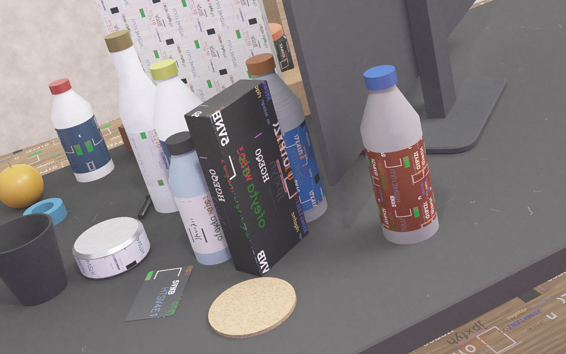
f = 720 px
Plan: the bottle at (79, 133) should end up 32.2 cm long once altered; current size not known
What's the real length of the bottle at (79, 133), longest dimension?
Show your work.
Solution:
Distance from the camera ≈ 106.3 cm
Endpoints: (57, 80), (98, 179)
Span in pixels = √((98 − 57)² + (179 − 80)²) = 107 px
Real span = distance from the camera × span in pixels / focal length = 106.3 × 107 / 720 = 15.8 cm
